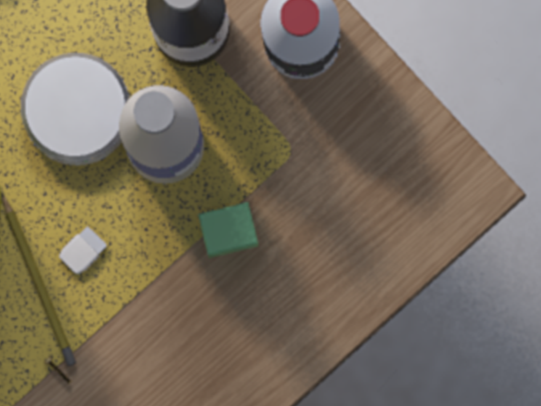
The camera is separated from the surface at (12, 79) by 12.5 feet.
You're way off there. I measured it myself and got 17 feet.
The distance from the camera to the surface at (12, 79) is 17 feet.
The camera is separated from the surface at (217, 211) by 16.8 feet.
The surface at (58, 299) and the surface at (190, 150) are 0.9 feet apart.
